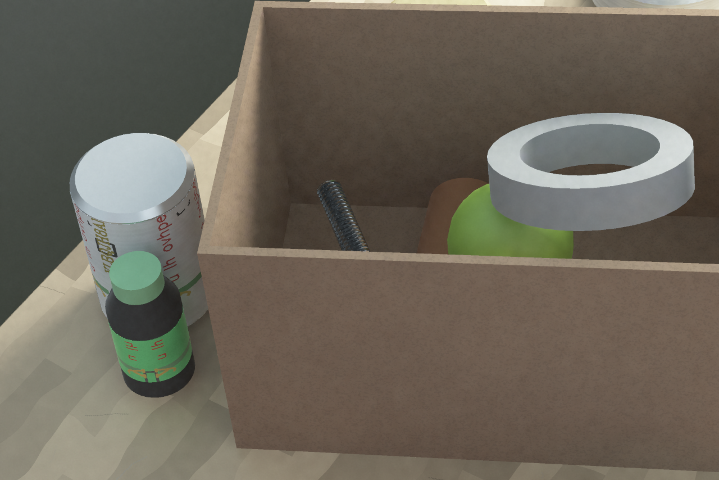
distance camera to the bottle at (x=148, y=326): 42.6 in.
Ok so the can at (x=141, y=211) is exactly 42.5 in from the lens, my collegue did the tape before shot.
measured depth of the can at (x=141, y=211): 42.5 in.
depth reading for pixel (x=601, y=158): 41.7 in.
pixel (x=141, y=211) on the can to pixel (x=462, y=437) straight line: 8.8 in.
